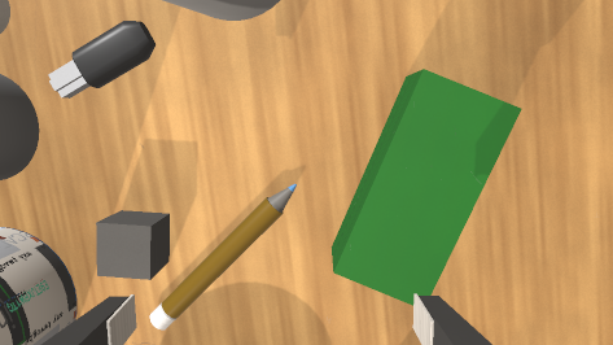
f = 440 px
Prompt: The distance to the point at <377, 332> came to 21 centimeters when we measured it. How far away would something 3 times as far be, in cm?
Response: 63 cm.

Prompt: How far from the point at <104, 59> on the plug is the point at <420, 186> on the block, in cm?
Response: 14.1 cm.

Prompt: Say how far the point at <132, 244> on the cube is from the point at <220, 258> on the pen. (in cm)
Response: 3.9 cm.

